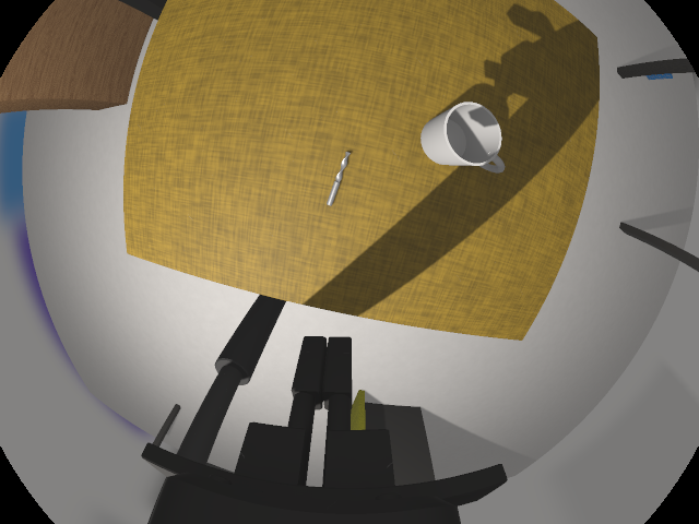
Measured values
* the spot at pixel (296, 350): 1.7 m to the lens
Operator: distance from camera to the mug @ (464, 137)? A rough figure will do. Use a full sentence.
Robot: The mug @ (464, 137) has a depth from the camera of 0.36 m.
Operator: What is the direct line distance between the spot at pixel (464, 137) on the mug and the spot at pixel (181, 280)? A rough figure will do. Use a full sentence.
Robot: As the crow flies, the spot at pixel (464, 137) on the mug to the spot at pixel (181, 280) is 1.87 m.
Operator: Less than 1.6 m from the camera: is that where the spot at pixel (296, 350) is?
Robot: No
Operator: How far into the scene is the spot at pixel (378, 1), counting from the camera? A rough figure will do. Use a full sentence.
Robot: The distance from the camera to the spot at pixel (378, 1) is 0.26 m.
